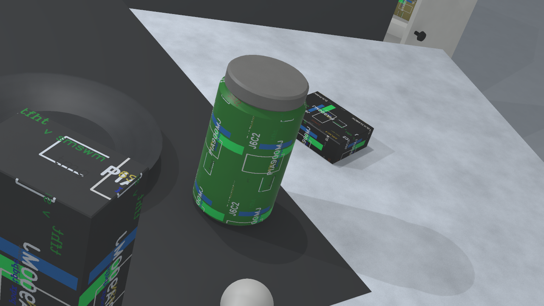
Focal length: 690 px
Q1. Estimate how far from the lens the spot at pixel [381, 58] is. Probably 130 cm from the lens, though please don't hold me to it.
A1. About 104.8 cm

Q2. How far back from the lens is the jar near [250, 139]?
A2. About 58.4 cm

